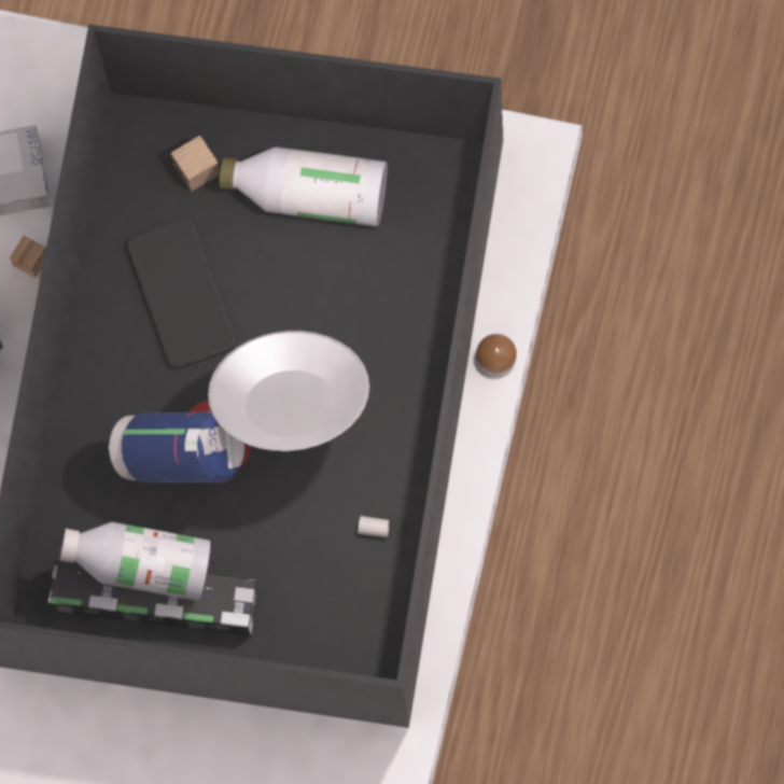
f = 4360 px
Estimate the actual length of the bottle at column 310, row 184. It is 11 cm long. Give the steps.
Physical span ≈ 11.0 cm (given)
Answer: 11.0 cm
